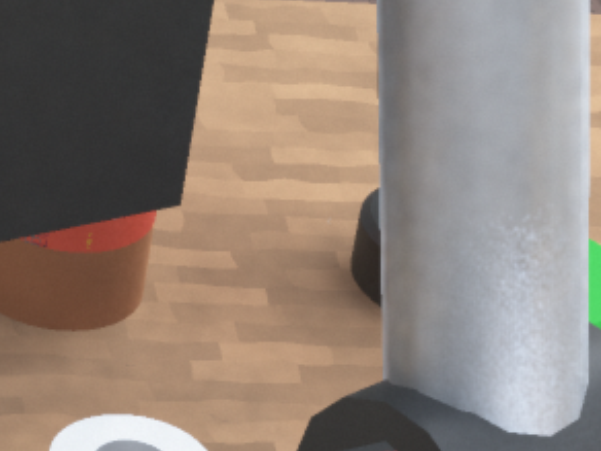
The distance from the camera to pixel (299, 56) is 2 m.
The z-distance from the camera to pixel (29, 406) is 1.8 m.
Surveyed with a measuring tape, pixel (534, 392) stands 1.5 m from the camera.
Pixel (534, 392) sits 1.5 m from the camera.
